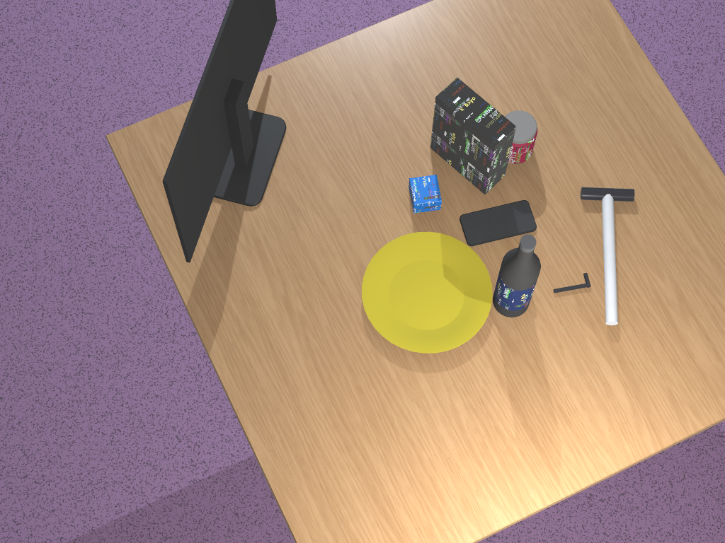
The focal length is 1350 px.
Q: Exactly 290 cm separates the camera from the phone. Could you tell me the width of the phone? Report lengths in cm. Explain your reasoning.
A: Depth ≈ 290.0 cm (as stated)
Edges: (494, 207), (501, 238)
Span in pixels = sqrt((501 - 494)^2 + (238 - 207)^2) = 32 px
Real span = depth * span in pixels / focal length = 290.0 * 32 / 1350 = 6.9 cm
